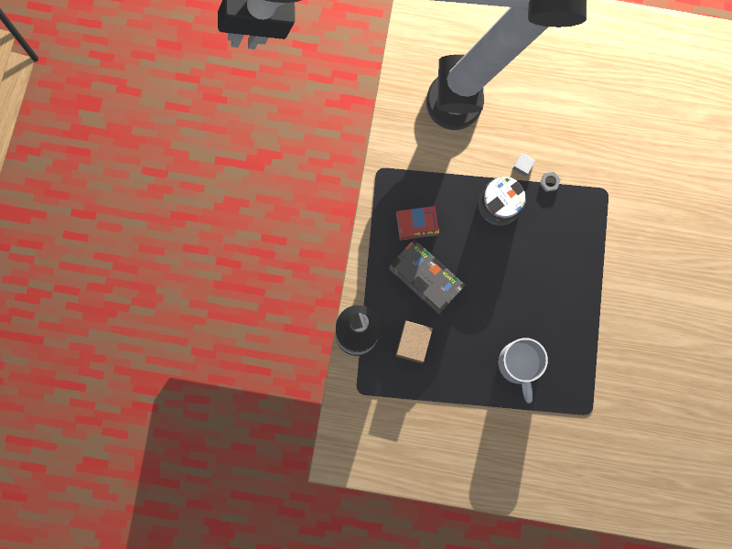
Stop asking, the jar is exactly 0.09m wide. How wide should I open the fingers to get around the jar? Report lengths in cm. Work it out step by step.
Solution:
Actual size = 9.0 cm (given)
Answer: 9.0 cm
